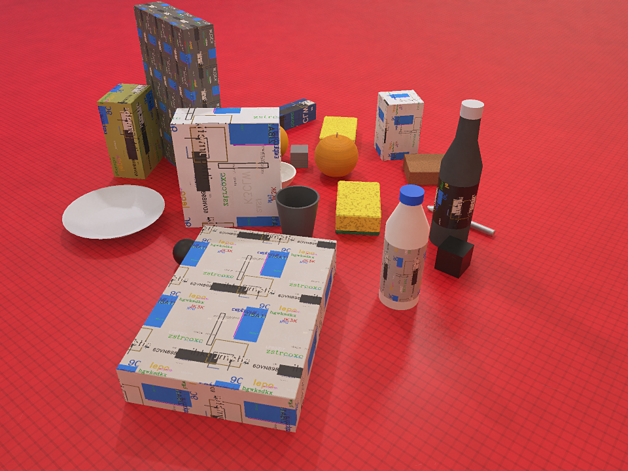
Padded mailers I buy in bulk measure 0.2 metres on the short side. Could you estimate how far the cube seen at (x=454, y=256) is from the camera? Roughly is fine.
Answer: 0.81 metres
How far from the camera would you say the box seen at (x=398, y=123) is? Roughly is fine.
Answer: 1.08 metres
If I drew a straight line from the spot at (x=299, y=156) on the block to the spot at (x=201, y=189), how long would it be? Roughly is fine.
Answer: 0.26 metres
